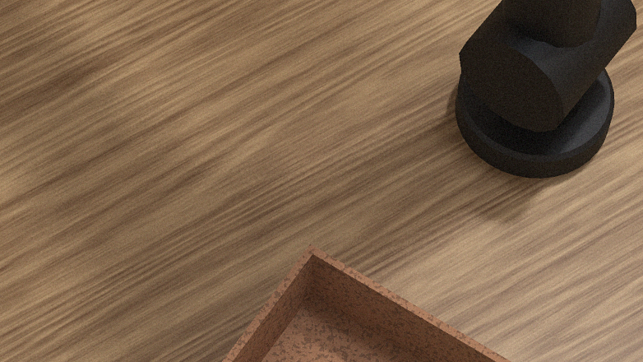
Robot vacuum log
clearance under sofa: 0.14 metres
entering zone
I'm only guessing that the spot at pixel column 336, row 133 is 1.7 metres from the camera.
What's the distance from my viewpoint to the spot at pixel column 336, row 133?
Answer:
1.84 metres.
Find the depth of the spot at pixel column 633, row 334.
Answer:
1.76 metres.
